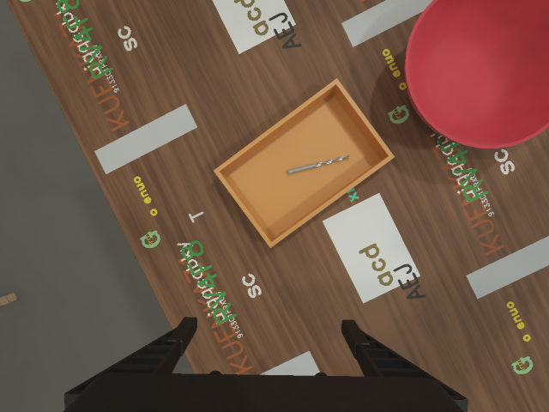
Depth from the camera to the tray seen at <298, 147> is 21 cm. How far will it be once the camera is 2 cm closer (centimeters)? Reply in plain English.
That comes to 19 cm.
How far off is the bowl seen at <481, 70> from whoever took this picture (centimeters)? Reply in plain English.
The camera is 20 cm from the bowl seen at <481, 70>.
